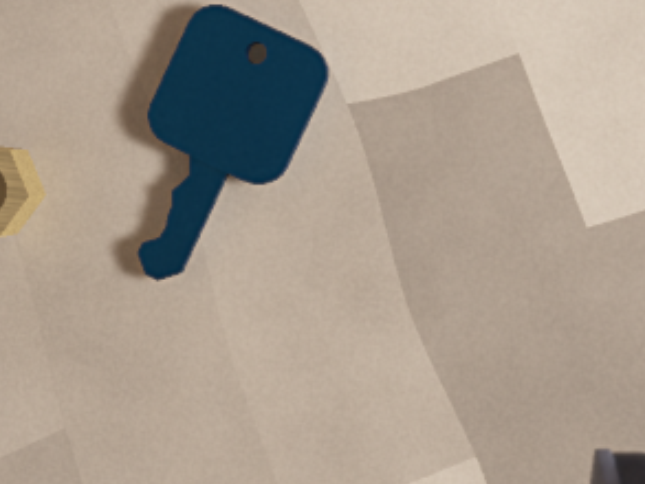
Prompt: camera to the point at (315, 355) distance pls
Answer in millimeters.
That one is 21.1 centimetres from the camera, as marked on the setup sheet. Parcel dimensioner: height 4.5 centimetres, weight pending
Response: 211 mm

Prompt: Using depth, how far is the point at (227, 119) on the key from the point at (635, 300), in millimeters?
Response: 81 mm

